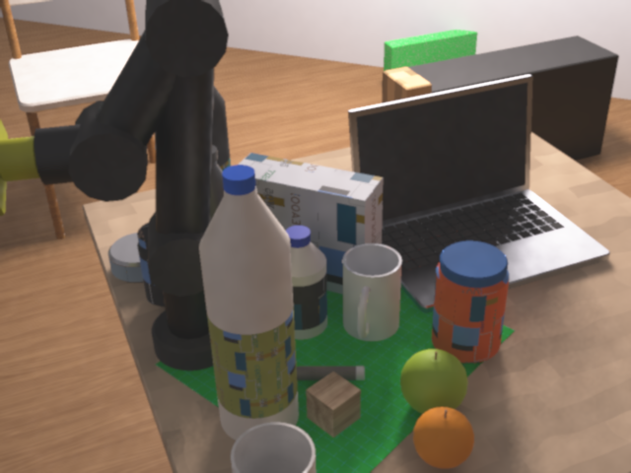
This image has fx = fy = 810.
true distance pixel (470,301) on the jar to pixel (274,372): 24.5 centimeters.
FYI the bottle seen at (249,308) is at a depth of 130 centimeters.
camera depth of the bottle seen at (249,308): 130 centimeters.
